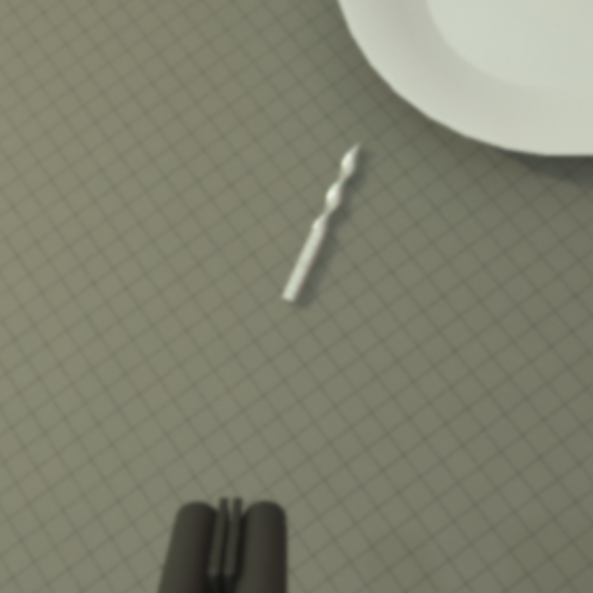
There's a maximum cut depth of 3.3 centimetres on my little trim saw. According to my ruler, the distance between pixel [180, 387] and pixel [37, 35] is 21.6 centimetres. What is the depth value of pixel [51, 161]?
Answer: 36.4 centimetres
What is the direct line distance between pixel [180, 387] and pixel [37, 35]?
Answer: 21.6 centimetres
